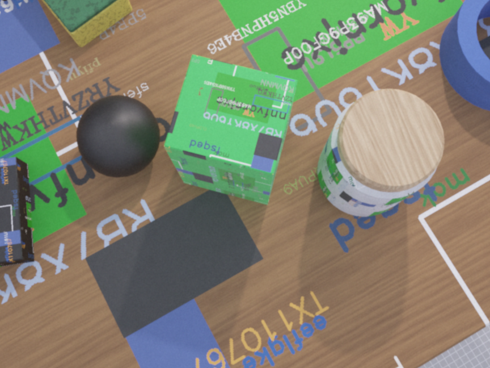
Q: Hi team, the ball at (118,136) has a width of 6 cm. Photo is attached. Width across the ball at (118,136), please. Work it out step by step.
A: Real span ≈ 6.0 cm (from the question)
So the width is 6.0 cm.
